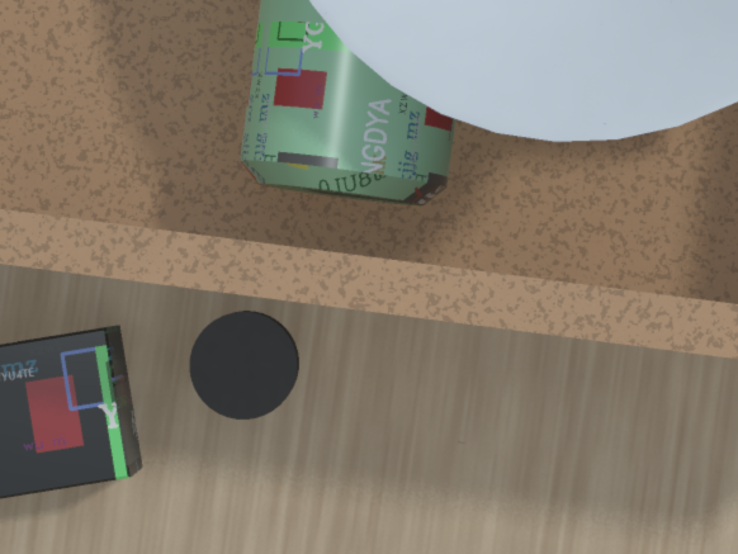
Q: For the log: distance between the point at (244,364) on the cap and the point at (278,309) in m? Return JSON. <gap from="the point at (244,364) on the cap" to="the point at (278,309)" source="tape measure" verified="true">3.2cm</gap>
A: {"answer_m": 0.032}
